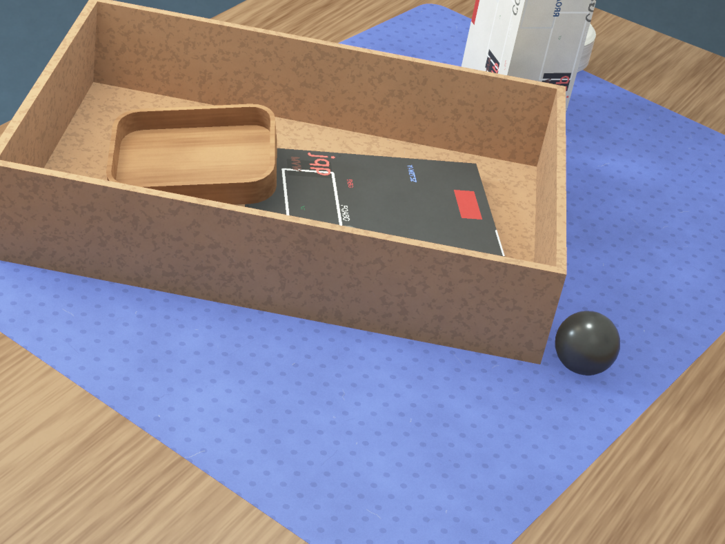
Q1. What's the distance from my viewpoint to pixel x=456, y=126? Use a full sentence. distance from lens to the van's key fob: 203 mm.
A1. The scene depth at pixel x=456, y=126 is 1157 mm.

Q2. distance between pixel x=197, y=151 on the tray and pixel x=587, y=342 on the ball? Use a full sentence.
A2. The segment joining pixel x=197, y=151 on the tray and pixel x=587, y=342 on the ball has a length of 330 mm.

